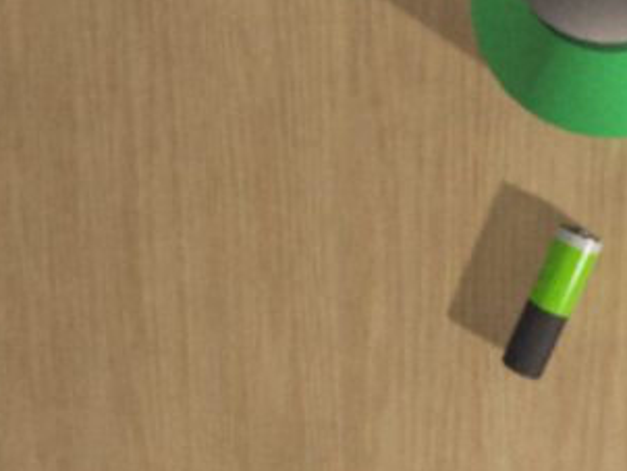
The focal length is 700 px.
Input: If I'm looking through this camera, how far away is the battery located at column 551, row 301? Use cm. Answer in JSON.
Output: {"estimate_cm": 21.5}
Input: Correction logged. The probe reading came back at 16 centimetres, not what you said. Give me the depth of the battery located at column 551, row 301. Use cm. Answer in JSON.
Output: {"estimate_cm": 16}
